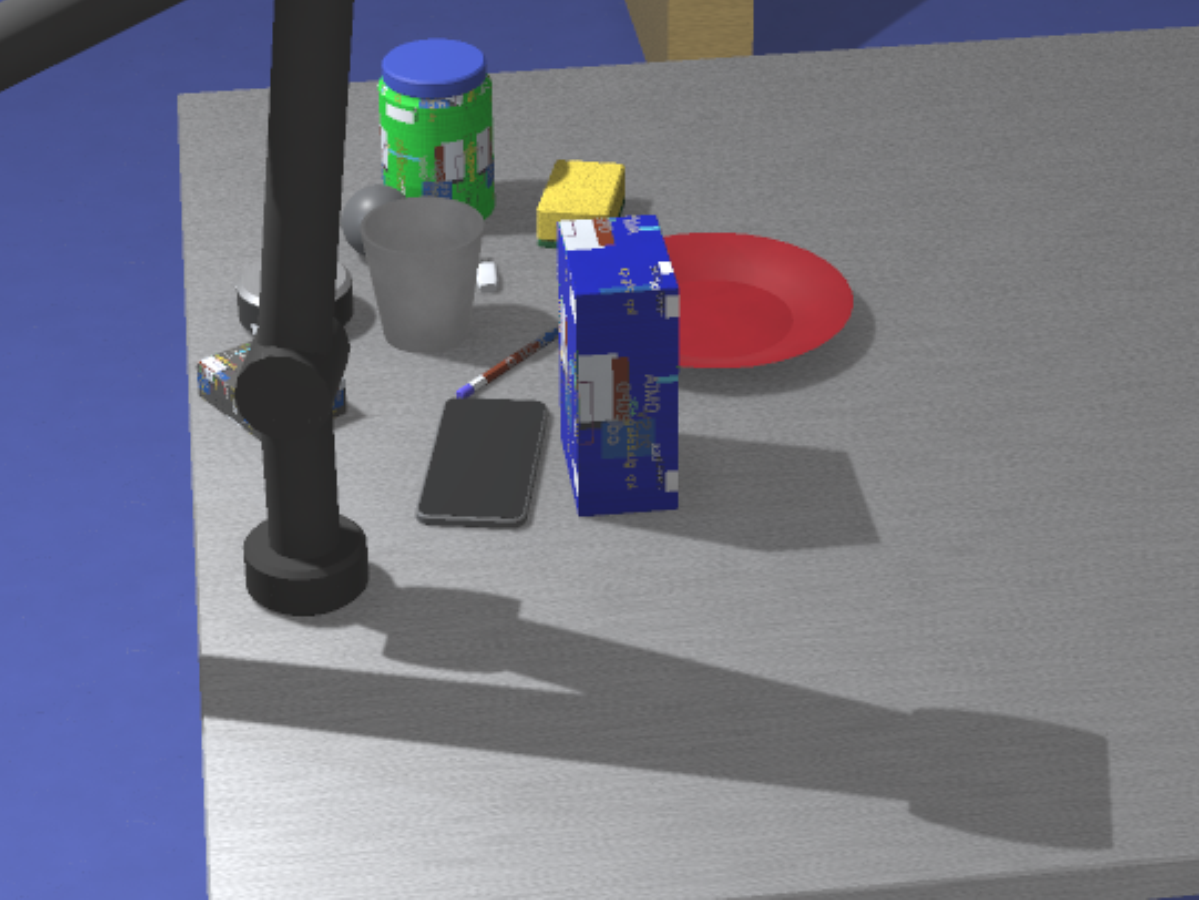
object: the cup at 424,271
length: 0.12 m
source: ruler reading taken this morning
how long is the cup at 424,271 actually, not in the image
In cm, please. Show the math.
Actual size ~ 12.0 cm, as given
So the length is 12.0 cm.
